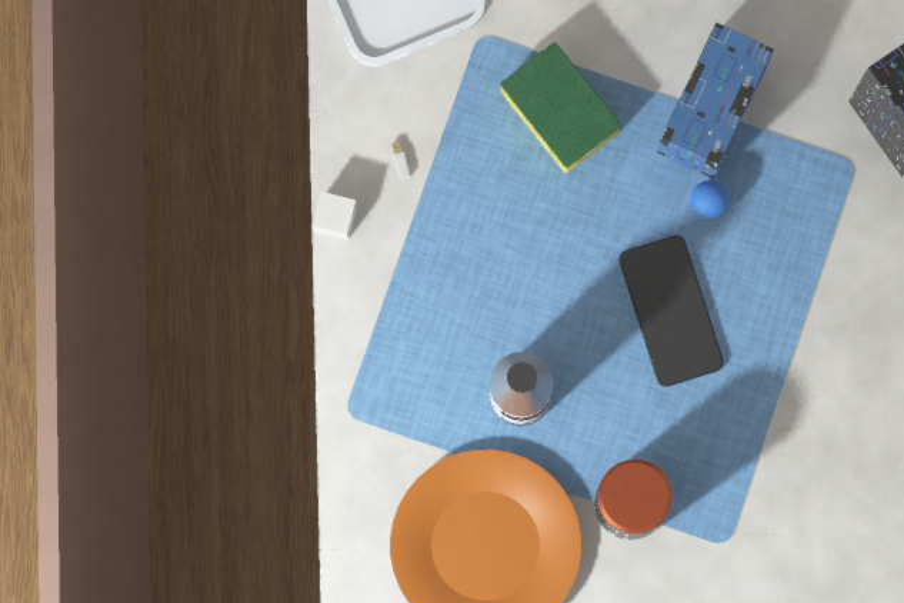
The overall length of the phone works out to 0.15 m.
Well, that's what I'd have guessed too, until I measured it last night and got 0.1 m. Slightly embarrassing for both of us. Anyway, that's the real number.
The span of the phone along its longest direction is 0.1 m.
